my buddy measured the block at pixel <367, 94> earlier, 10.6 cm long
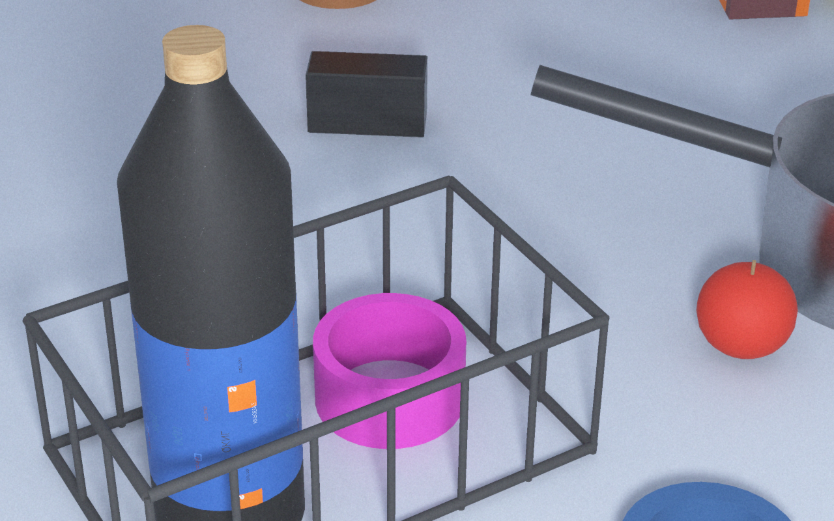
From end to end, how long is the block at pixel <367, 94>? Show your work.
Real size = 10.6 cm (your figure)
No estimate is needed, so the answer is 10.6 cm.
